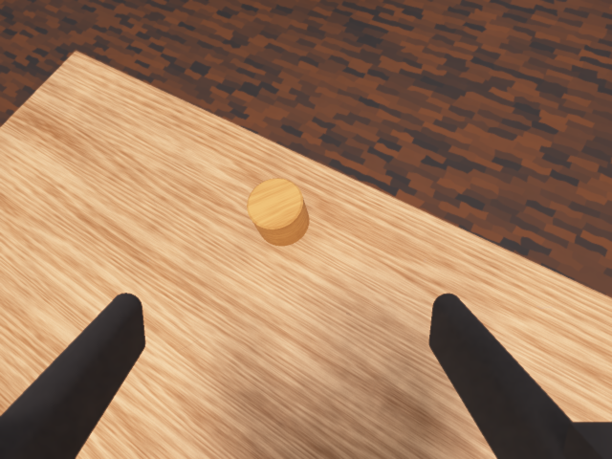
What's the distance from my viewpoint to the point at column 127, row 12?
Seen from the camera, the point at column 127, row 12 lies at a depth of 162.5 centimeters.
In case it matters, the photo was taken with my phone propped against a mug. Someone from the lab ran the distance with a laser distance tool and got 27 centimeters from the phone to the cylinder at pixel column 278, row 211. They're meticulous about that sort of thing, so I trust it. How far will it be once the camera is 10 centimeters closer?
That would be 17 centimeters.
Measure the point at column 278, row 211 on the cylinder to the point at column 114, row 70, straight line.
The distance from the point at column 278, row 211 on the cylinder to the point at column 114, row 70 is 24.6 centimeters.
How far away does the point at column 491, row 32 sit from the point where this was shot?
Measured from the camera, the point at column 491, row 32 is 134.9 centimeters away.
